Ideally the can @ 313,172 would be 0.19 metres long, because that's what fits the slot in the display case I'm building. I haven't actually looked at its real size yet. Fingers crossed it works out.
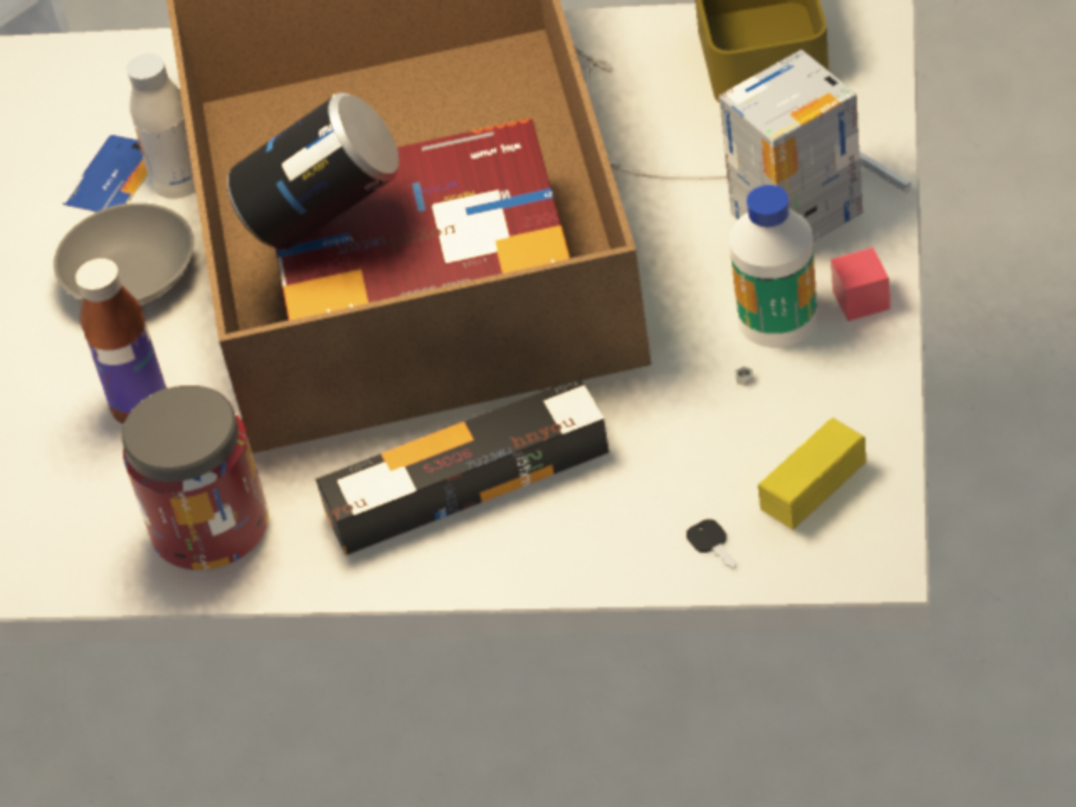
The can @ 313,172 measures 0.07 metres across.
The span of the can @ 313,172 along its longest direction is 0.13 metres.
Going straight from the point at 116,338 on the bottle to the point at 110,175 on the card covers 0.3 metres.
